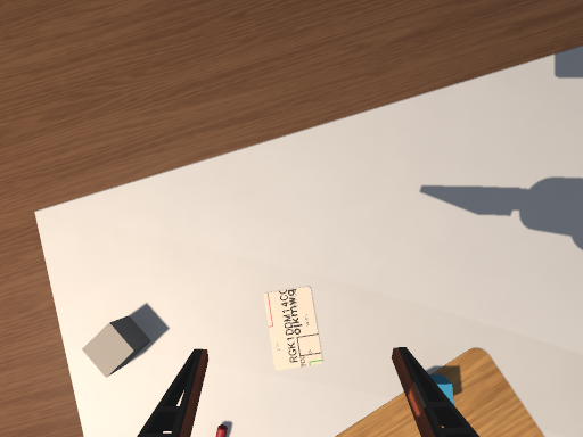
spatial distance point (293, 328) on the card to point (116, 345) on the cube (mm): 186
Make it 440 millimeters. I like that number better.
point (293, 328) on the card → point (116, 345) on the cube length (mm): 186
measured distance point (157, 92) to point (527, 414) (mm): 1188
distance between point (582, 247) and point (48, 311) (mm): 1302
